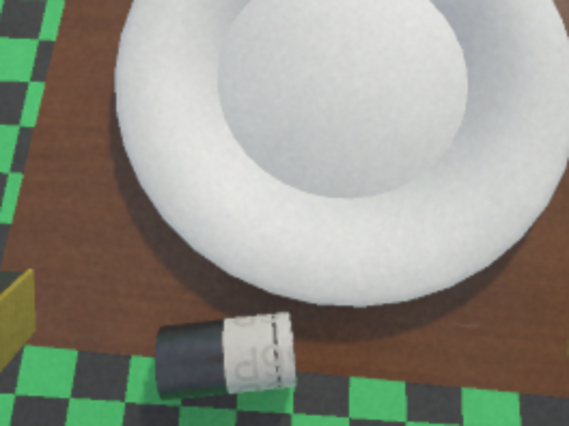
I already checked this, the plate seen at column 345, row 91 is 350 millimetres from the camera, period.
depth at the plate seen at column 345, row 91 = 350 millimetres.
